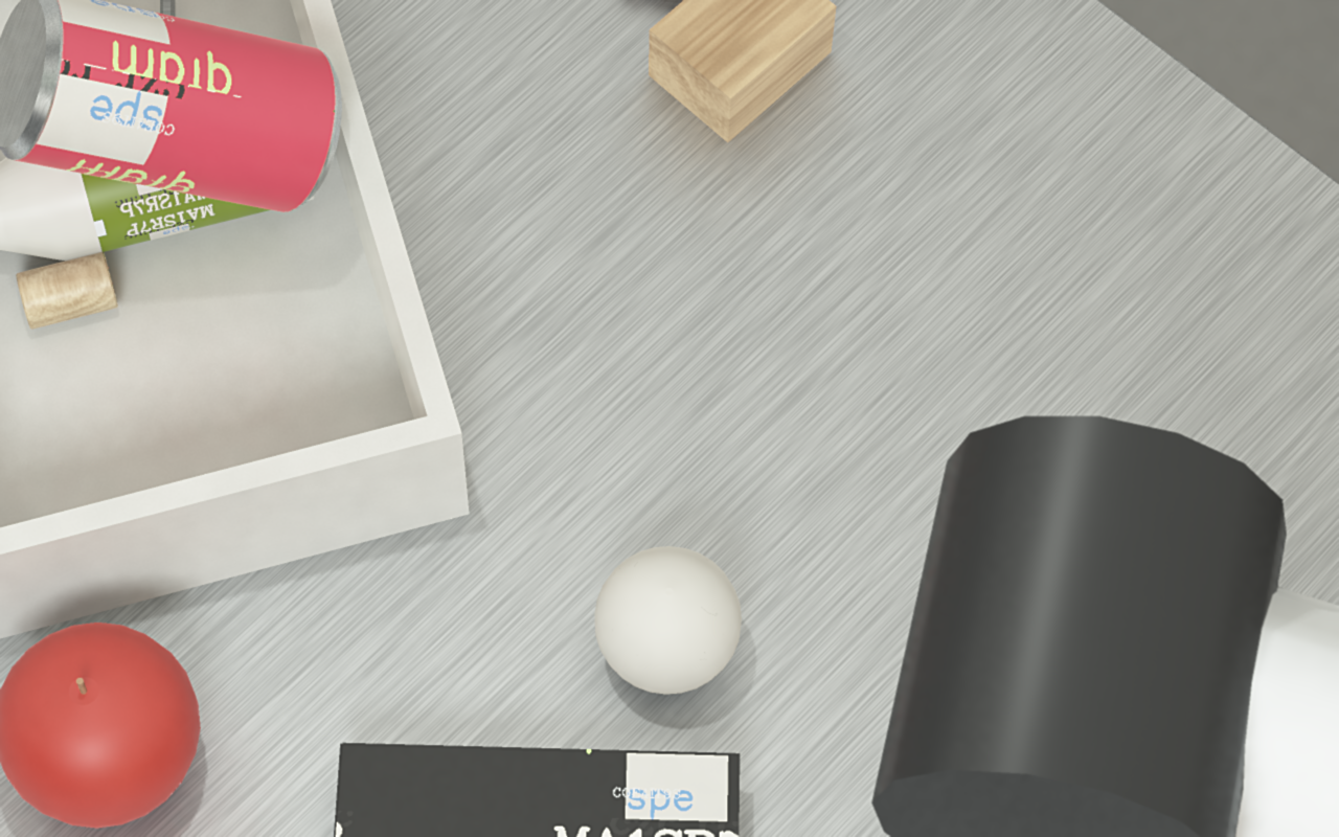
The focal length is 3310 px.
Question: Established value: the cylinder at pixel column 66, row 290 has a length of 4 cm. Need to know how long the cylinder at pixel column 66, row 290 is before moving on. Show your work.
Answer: Real size = 4.0 cm (as stated)
No estimate is needed, so the answer is 4.0 cm.
